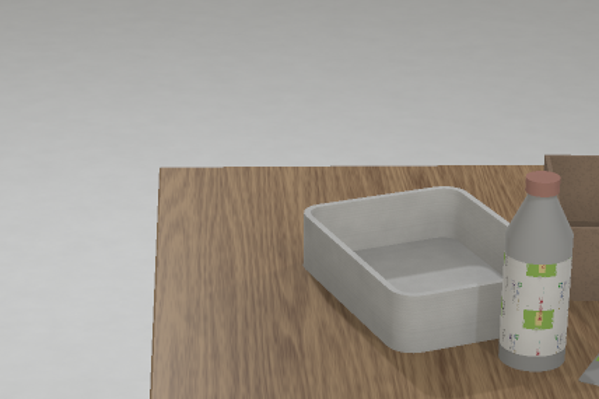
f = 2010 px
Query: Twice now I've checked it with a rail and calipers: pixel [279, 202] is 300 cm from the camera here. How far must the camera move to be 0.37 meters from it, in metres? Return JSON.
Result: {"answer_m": 2.63}
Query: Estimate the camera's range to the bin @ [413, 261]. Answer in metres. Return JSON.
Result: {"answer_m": 2.79}
